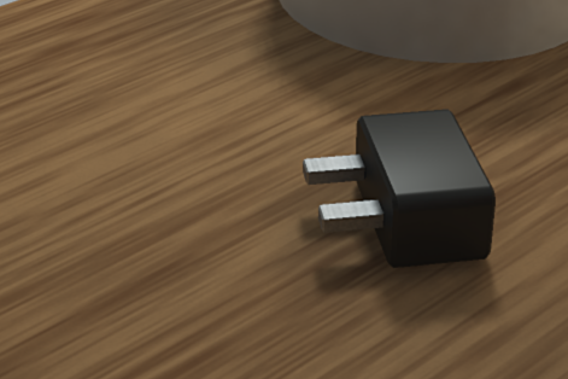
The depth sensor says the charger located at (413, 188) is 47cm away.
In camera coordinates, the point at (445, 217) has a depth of 47cm.
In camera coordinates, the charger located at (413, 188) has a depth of 47cm.
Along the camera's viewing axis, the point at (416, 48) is 61cm out.
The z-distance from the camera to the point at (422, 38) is 61cm.
